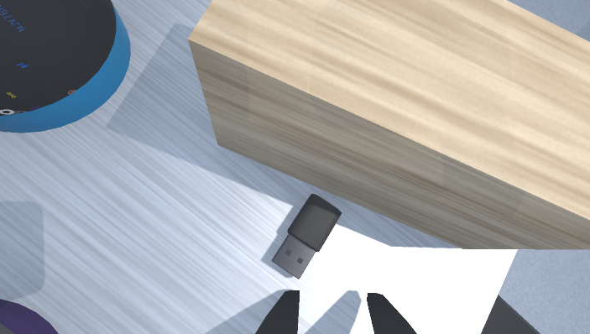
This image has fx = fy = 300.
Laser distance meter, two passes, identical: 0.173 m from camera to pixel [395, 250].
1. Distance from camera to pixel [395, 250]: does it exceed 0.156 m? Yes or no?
yes
